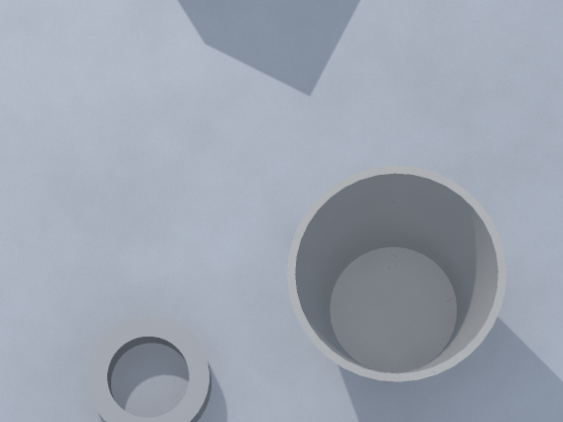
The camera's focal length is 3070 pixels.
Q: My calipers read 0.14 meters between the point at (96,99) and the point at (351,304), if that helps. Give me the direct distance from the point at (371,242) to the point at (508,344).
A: Approx. 0.07 meters.
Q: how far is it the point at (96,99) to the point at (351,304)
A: 0.14 meters.
